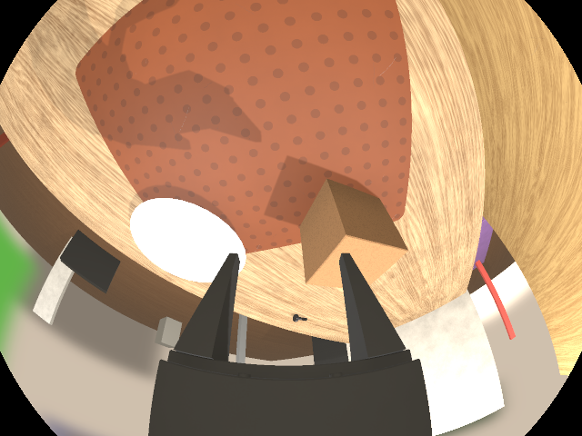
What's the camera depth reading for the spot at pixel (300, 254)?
About 28.3 centimeters.

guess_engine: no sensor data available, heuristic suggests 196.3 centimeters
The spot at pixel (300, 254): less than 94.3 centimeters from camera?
Yes.

